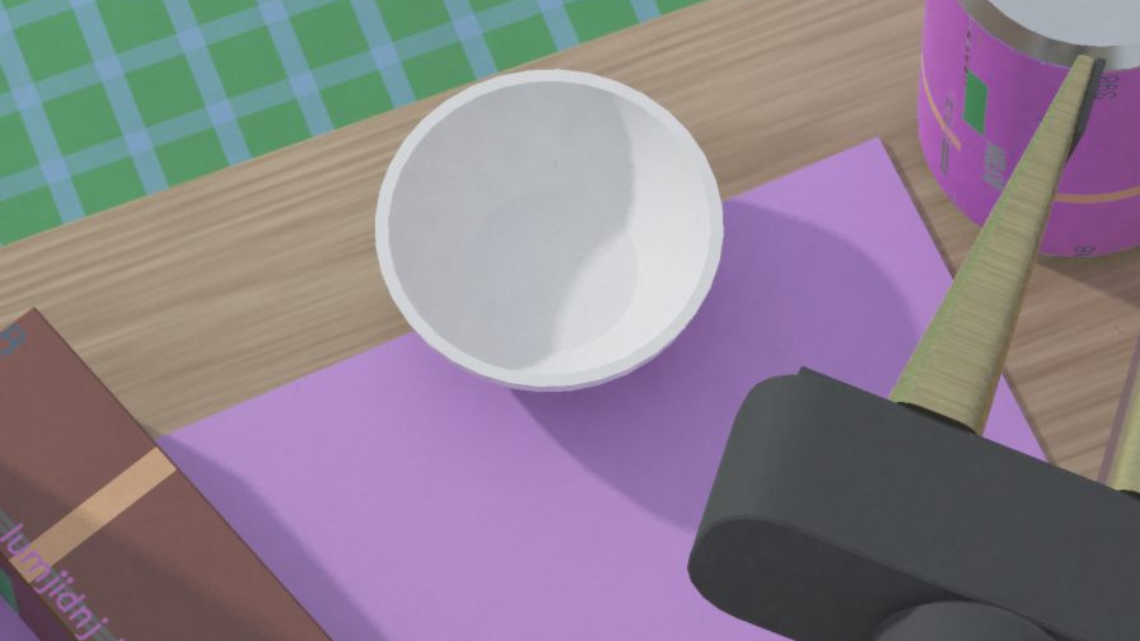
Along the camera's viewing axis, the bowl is 1.63 meters out.
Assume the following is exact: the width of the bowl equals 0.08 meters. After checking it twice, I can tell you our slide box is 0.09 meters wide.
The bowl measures 0.08 meters across.
